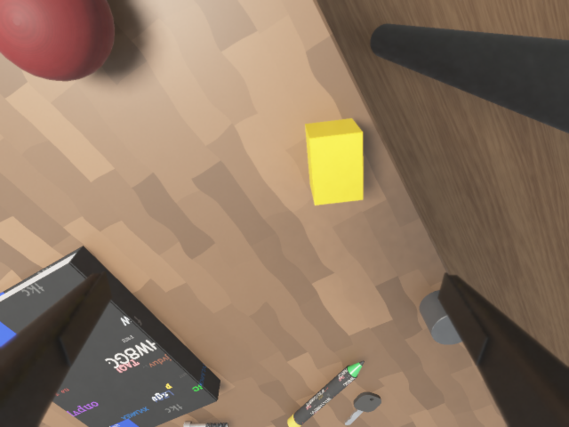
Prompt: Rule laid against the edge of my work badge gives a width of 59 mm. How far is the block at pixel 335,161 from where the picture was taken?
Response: 218 mm

